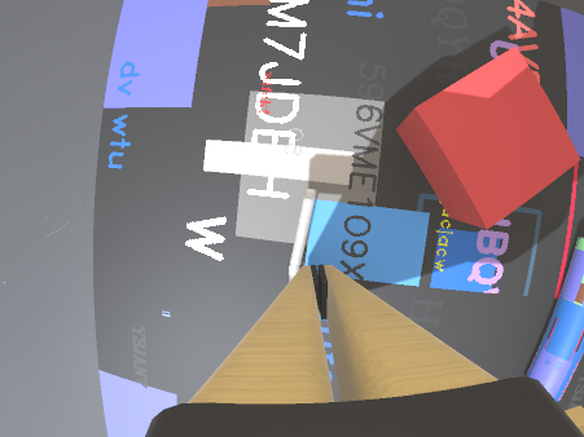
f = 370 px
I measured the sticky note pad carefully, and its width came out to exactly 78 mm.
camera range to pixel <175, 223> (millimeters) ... 154
